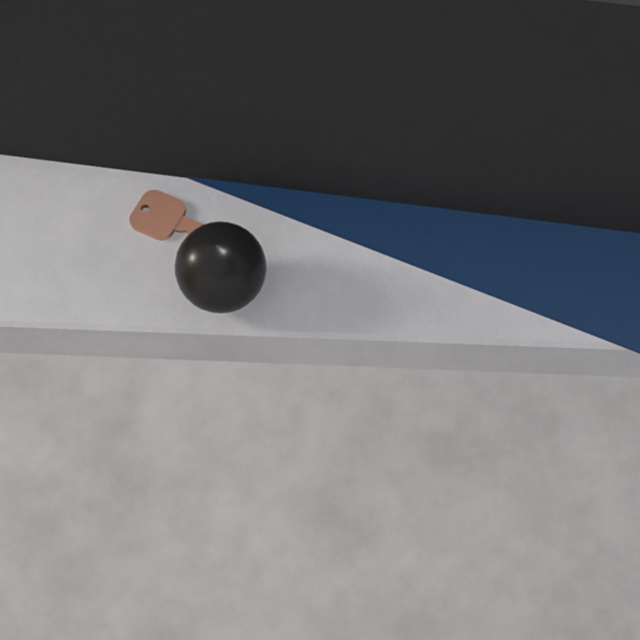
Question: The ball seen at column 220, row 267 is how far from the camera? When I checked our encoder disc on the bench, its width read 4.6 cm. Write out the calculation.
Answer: Real span ≈ 3.9 cm
Endpoints: (188, 234), (252, 299)
Span in pixels = √((252 - 188)² + (299 - 234)²) = 91 px
Focal length ≈ 2690 px
Distance = focal length · real span / span in pixels = 2690 · 3.9 / 91 = 115.3 cm
